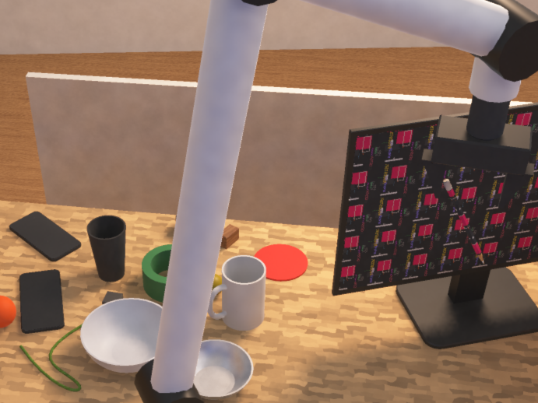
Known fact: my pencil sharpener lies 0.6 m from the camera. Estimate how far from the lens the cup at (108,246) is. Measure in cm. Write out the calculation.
Physical size ≈ 5.8 cm
Edge pixels: (92, 248), (124, 248)
Size in pixels = 124 - 92 = 32 px
Focal length ≈ 910 px
Distance from the camera = focal length · physical size / size in pixels = 910 · 5.8 / 32 = 164.9 cm
